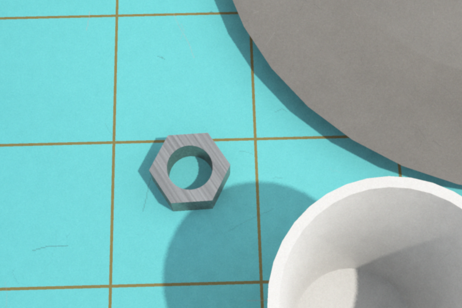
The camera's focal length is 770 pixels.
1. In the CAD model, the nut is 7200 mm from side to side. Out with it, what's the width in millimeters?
It looks closer to 29 mm, so I'd double-check that 7200 mm.
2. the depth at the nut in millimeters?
286 mm
